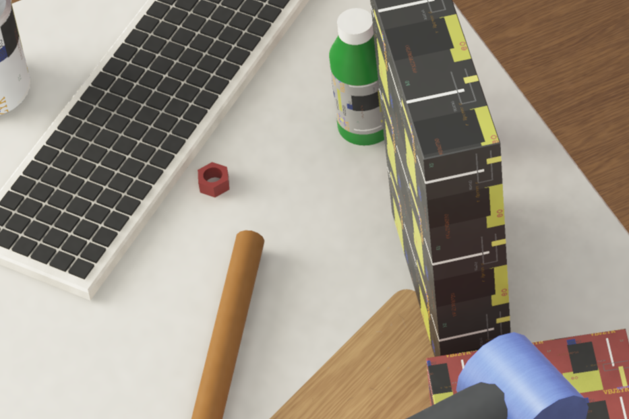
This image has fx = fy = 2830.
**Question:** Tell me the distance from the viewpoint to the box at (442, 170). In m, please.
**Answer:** 2.08 meters.

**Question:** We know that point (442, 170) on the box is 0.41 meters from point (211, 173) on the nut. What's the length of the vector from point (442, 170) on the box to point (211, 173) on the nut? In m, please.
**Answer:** 0.41 meters.

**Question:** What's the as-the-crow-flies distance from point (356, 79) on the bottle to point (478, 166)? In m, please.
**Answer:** 0.33 meters.

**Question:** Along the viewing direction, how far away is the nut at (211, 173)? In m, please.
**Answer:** 2.47 meters.

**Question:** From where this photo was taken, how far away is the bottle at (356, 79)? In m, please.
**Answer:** 2.42 meters.

